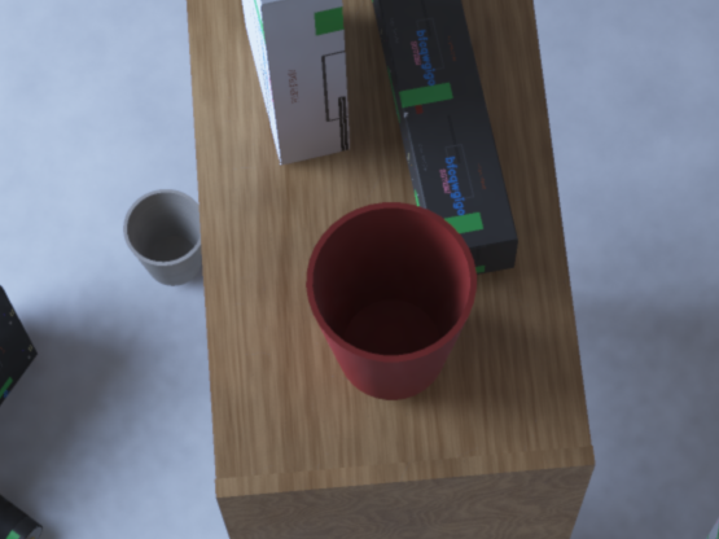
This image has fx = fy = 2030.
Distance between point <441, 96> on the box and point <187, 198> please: Approximately 0.66 m.
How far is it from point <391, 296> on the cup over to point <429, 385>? Approximately 0.049 m.
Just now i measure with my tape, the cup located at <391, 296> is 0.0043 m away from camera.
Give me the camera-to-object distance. That 0.0043 m doesn't fit this picture. I'd estimate 1.02 m.
